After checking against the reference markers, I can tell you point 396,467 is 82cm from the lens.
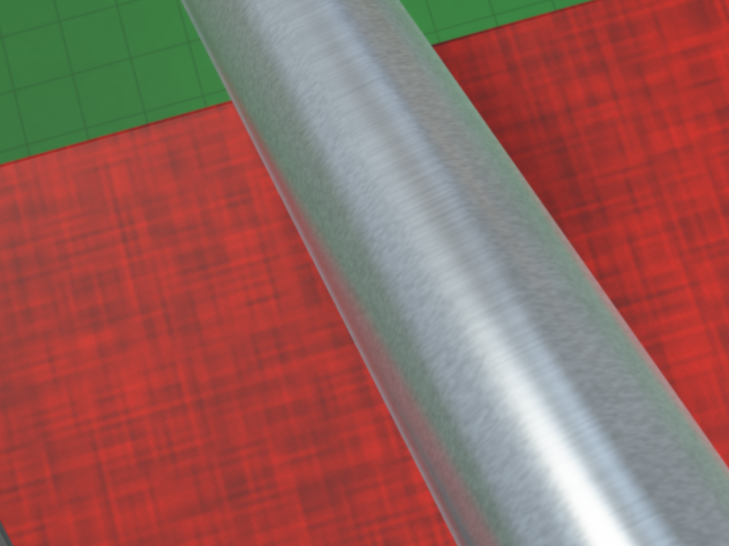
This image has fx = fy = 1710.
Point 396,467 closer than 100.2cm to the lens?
yes
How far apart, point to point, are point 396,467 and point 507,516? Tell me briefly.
Straight line: 46.3cm.
